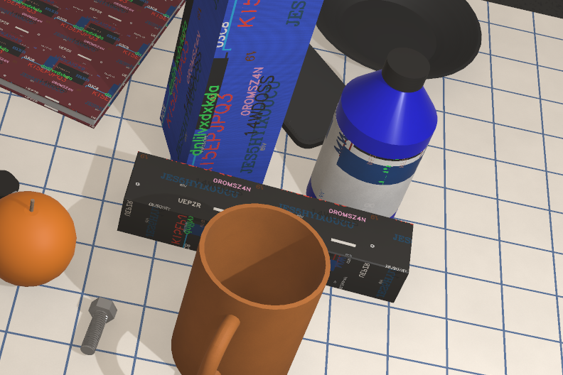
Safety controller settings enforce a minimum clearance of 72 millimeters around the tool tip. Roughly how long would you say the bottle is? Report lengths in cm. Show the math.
Distance from the camera ≈ 87.8 cm
Edges: (352, 207), (411, 49)
Size in pixels = √((411 - 352)² + (207 - 49)²) = 169 px
Focal length ≈ 1260 px
Physical size = distance from the camera × size in pixels / focal length = 87.8 × 169 / 1260 = 11.8 cm
